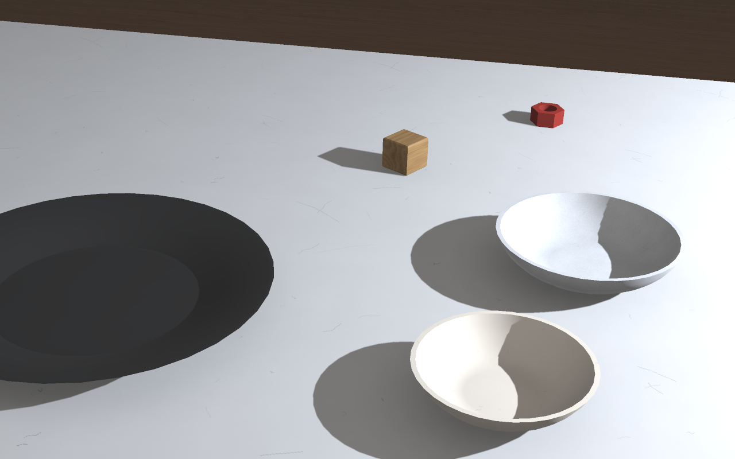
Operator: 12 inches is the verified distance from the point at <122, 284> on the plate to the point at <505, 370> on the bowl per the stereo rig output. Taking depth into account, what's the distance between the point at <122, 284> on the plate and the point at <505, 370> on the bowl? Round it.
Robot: 12 inches
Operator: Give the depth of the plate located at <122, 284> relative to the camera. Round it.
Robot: roughly 32 inches
